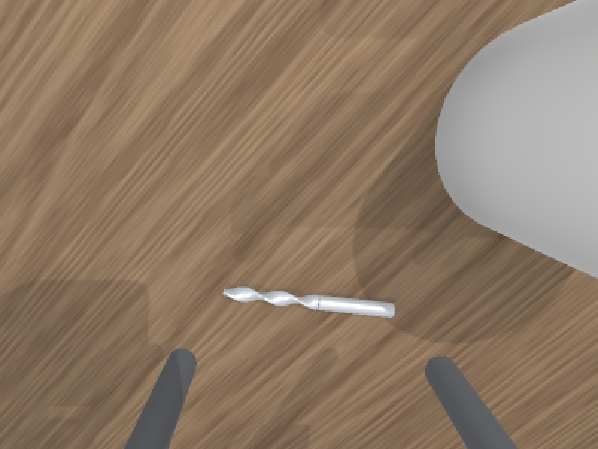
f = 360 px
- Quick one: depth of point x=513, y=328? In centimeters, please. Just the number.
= 16.5
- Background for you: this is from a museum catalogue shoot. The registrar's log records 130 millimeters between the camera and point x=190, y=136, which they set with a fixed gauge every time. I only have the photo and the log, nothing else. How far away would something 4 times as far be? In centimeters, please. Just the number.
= 52
